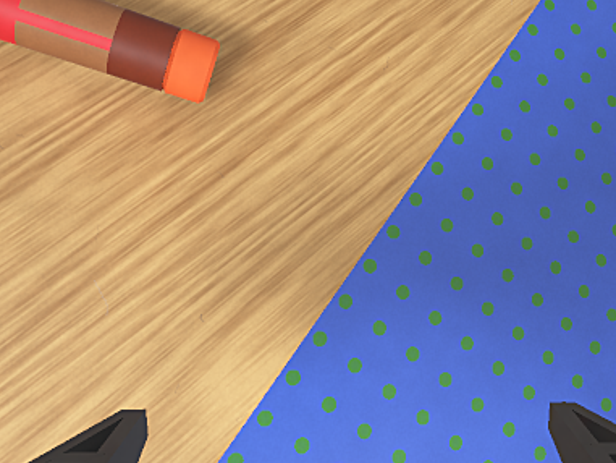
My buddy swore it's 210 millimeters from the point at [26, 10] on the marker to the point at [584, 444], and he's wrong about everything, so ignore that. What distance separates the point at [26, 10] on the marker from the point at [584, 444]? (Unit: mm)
144 millimeters
